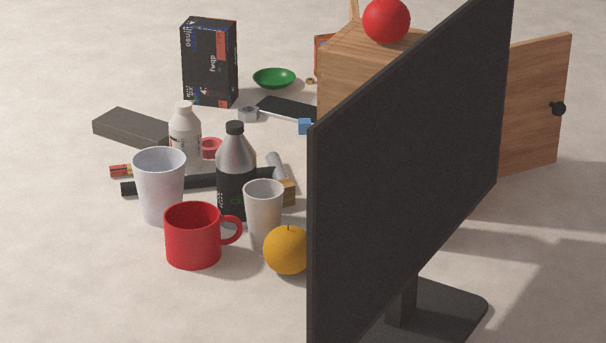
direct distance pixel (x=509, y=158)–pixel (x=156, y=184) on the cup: 2 feet
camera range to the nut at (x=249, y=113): 7 feet
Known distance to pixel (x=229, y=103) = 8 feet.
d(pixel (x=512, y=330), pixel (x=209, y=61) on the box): 3 feet
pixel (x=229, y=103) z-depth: 8 feet
